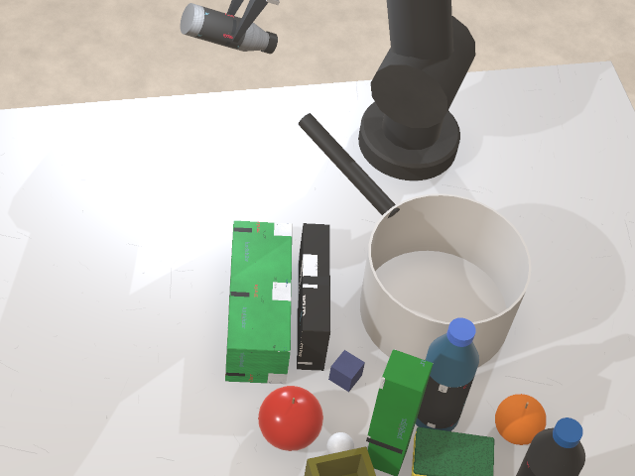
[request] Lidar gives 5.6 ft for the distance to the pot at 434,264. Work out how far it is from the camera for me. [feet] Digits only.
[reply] 5.6
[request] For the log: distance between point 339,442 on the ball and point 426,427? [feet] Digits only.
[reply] 0.4
